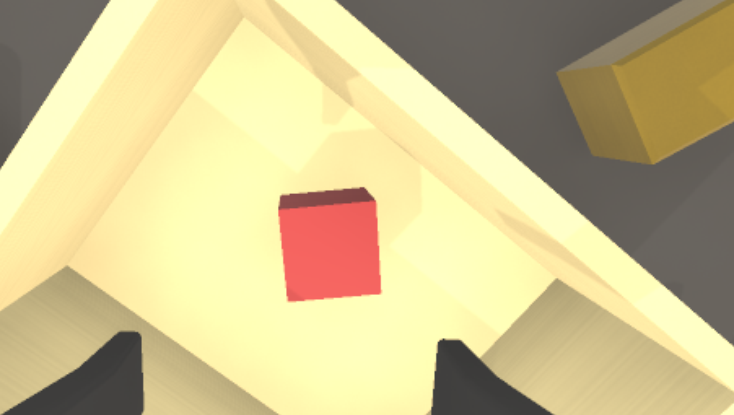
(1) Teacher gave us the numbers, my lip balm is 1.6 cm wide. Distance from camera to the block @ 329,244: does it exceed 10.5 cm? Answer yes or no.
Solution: Yes.
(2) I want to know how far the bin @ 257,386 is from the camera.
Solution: The camera sees the bin @ 257,386 at a depth of 19.8 cm.
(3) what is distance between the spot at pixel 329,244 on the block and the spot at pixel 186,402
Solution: The segment joining the spot at pixel 329,244 on the block and the spot at pixel 186,402 has a length of 6.9 cm.
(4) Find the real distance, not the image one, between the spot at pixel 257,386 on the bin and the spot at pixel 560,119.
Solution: Measured in 3D, the distance from the spot at pixel 257,386 on the bin to the spot at pixel 560,119 is 14.3 cm.
